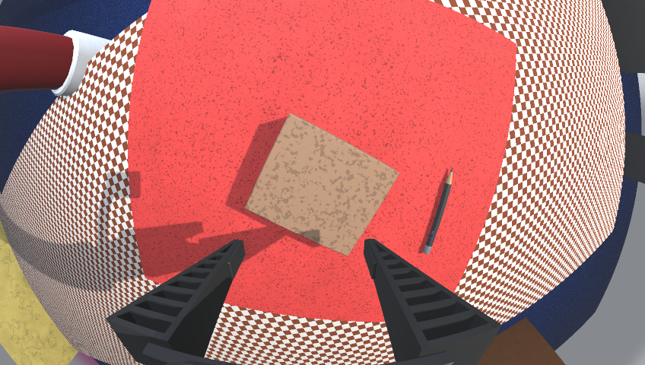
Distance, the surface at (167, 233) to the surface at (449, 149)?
30.6 centimeters
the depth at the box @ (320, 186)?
17.4 centimeters
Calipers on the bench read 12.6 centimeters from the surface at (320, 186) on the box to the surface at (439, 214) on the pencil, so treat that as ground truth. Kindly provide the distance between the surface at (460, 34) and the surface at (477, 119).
8.8 centimeters
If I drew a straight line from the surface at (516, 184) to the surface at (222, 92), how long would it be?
33.5 centimeters
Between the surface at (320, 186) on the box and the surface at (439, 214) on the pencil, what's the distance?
12.6 centimeters
